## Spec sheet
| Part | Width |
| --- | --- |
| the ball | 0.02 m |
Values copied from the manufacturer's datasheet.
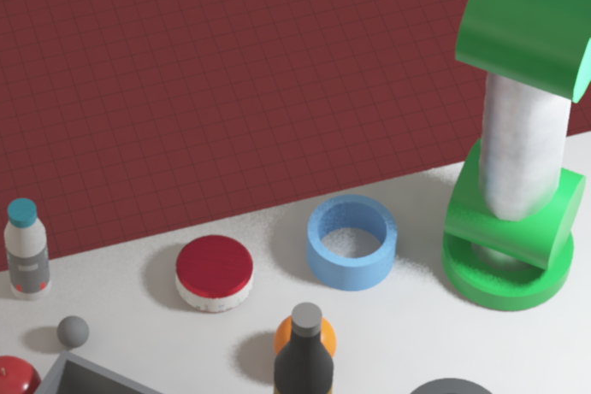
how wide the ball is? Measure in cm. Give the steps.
Actual size = 2.0 cm (your figure)
So the width is 2.0 cm.
